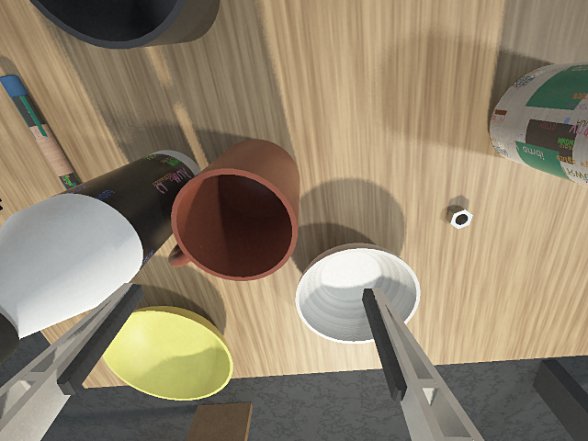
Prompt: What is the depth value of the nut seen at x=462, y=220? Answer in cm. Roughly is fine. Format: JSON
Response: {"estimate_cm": 24}

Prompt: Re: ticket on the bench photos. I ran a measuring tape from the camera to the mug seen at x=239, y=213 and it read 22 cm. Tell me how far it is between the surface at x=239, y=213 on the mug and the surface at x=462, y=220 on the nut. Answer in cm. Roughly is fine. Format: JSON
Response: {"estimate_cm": 18}

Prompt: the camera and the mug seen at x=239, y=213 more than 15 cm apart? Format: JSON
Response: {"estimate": true}

